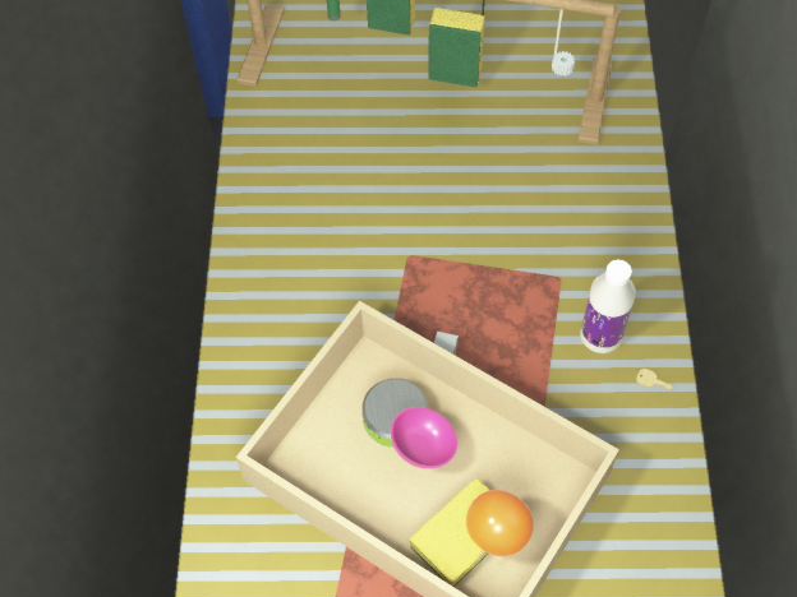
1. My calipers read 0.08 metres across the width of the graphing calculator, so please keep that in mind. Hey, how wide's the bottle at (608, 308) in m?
About 0.05 metres
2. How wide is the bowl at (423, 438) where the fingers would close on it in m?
About 0.09 metres
